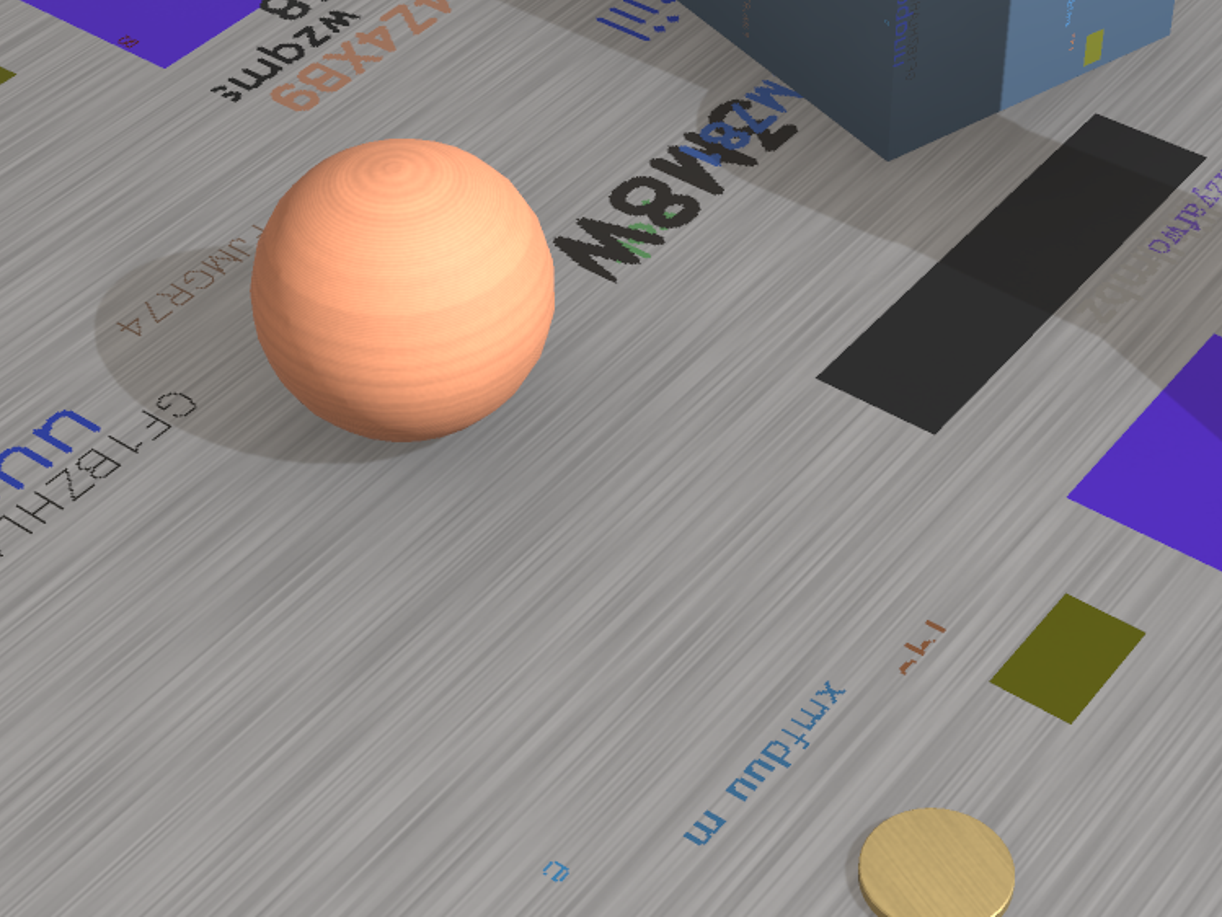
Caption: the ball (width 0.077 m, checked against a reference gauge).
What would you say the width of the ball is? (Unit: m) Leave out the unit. 0.077
